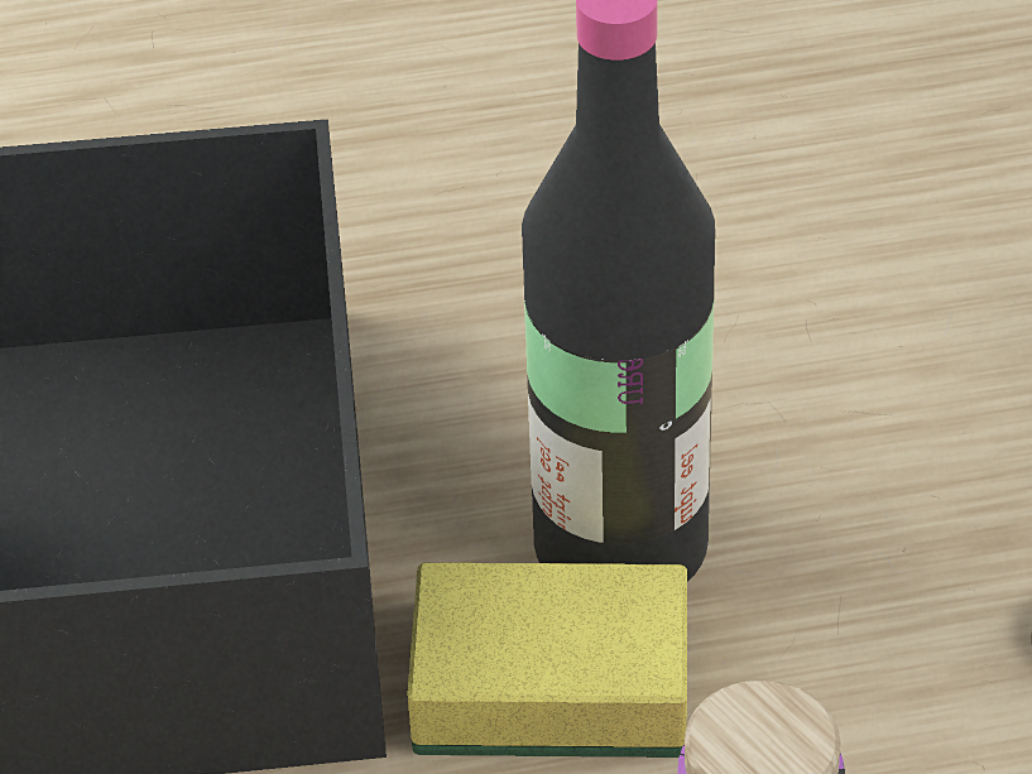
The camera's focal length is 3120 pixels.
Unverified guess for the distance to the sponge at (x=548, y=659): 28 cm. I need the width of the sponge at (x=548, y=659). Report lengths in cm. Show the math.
Distance from the camera ≈ 126.3 cm
Edges: (411, 658), (686, 661)
Size in the image = √((686 − 411)² + (661 − 658)²) = 275 px
Real size = distance from the camera × size in the image / focal length = 126.3 × 275 / 3120 = 11.1 cm
